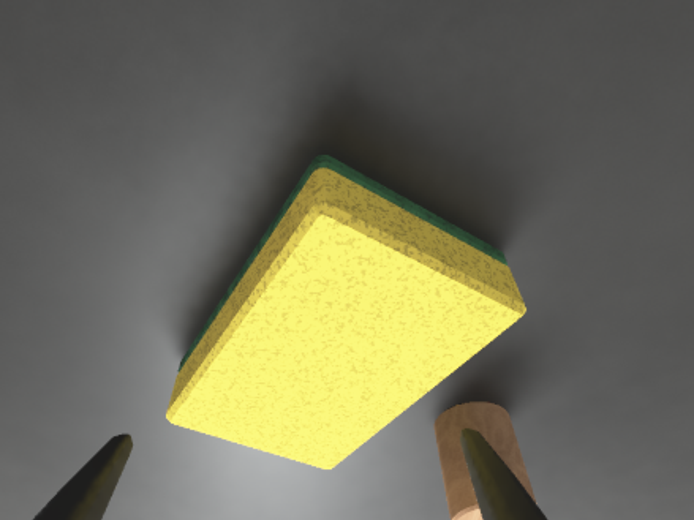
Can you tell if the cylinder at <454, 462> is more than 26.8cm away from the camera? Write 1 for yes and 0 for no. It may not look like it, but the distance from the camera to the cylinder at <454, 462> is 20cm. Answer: 0
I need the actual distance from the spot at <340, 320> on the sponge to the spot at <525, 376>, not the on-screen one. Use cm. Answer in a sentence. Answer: It comes to 10.2cm.
